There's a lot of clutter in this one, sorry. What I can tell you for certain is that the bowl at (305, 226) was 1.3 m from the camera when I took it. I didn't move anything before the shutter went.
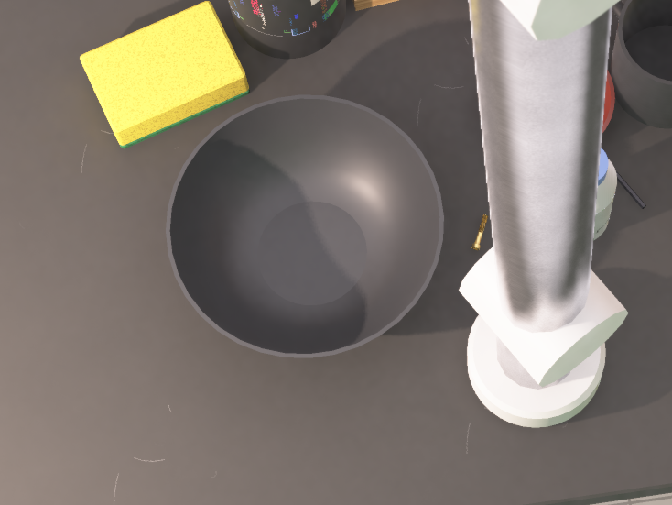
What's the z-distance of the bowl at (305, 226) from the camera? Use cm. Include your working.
Depth ≈ 130.0 cm (as stated)
No estimate is needed, so the answer is 130.0 cm.
